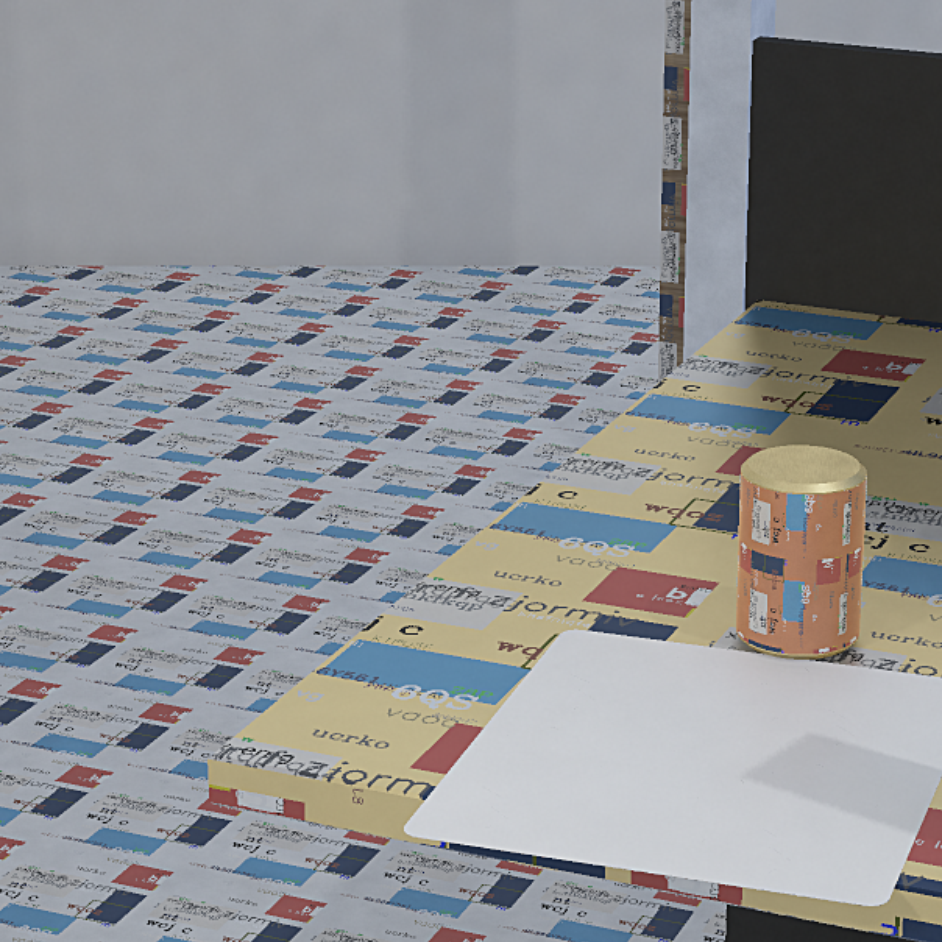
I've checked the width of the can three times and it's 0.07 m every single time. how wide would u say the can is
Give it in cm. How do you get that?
Physical span = 7.0 cm (from the question)
Answer: 7.0 cm
